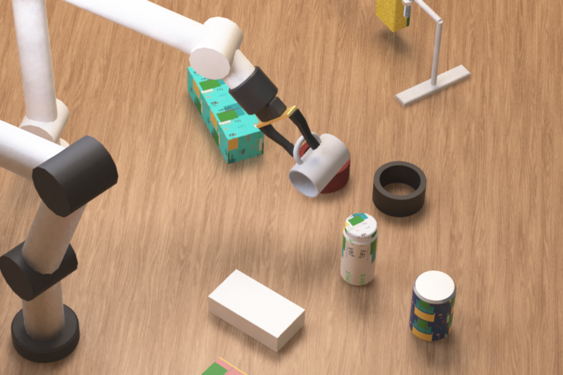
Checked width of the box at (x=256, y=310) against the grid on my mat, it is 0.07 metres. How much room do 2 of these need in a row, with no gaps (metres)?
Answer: 0.14 metres
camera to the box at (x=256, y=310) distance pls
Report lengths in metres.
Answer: around 2.76 metres
